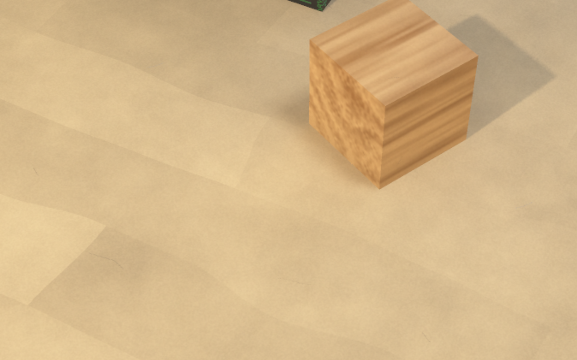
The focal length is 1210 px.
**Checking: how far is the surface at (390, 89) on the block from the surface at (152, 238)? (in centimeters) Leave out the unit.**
11.6

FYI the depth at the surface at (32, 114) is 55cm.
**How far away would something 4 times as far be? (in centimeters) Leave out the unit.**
220

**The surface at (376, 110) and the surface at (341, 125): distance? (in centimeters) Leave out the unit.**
3.4

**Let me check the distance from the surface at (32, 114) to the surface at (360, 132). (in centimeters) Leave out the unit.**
15.2

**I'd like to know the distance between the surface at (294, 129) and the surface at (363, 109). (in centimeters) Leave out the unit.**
5.4

